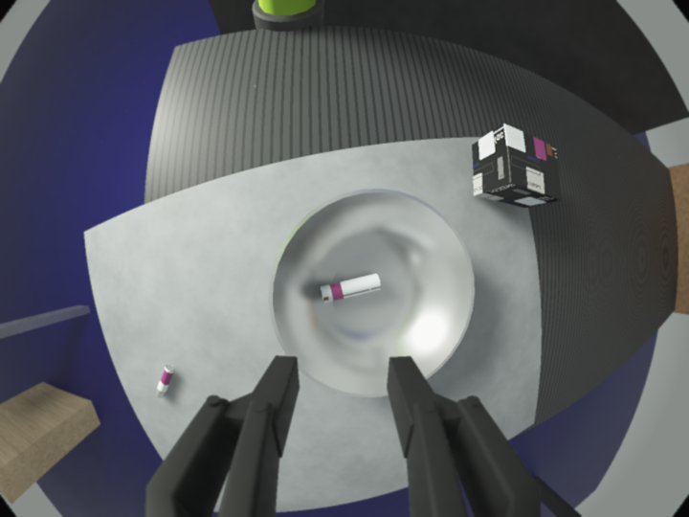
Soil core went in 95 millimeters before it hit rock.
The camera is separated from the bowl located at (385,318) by 234 millimeters.
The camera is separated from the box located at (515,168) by 188 millimeters.
